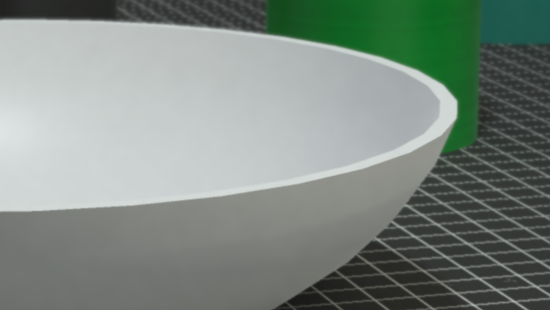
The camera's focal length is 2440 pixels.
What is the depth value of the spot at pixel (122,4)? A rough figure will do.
79 cm, roughly.

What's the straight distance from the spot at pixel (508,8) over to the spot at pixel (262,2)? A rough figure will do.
I get 10 cm.

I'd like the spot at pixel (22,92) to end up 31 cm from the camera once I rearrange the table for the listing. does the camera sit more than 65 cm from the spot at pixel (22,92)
no

